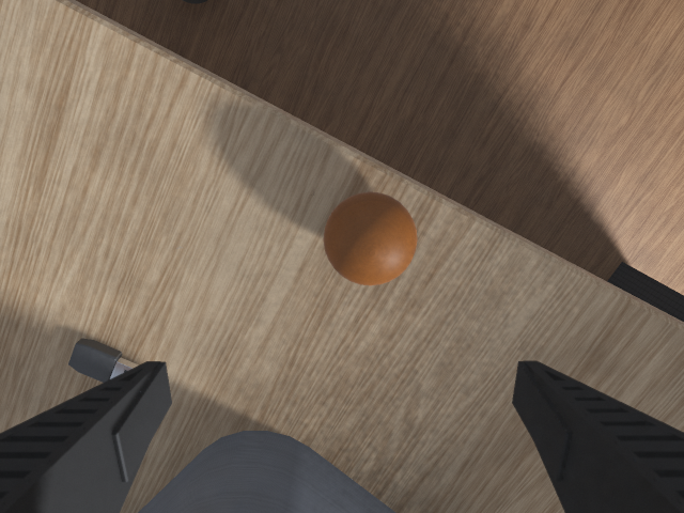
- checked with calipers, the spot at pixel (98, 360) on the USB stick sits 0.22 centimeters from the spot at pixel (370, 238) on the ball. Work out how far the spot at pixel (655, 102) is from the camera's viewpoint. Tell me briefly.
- Approximately 76.1 centimeters.
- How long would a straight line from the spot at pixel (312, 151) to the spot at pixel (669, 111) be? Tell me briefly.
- Roughly 84 centimeters in a straight line.
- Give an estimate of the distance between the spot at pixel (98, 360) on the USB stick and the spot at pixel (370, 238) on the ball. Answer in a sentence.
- I think there's been a mix-up: it looks like 15.7 centimeters, not 0.22 centimeters.
